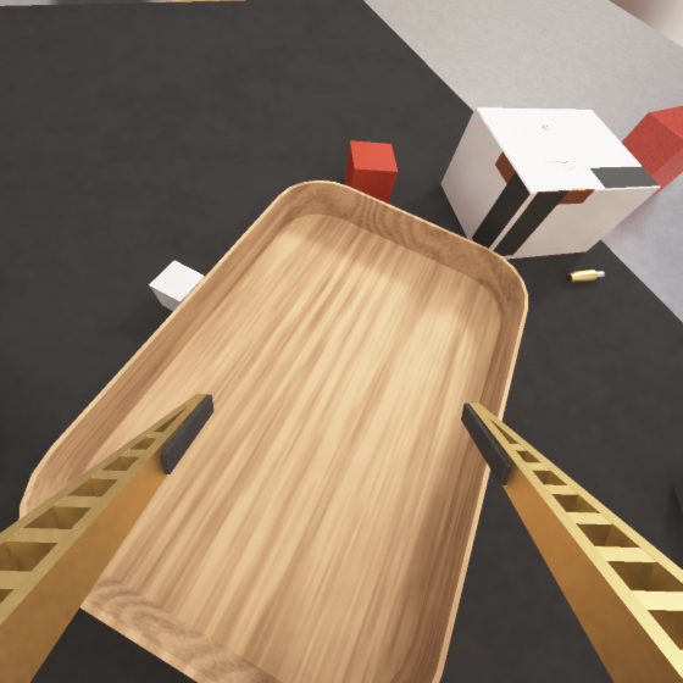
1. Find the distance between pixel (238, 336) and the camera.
20.6 cm
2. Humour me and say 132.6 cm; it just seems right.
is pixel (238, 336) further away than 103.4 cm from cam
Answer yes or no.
no
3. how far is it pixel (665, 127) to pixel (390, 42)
187.5 cm
